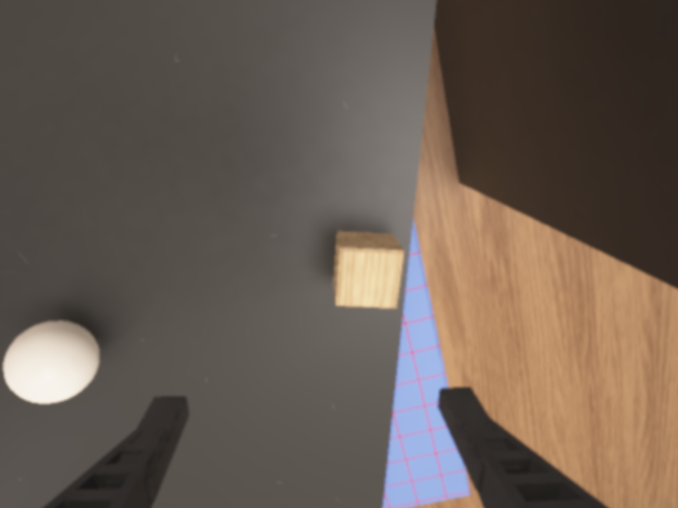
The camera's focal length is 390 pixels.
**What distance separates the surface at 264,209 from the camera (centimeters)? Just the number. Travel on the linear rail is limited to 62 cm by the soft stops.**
20.5

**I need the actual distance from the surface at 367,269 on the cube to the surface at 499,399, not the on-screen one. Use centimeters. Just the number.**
144.2

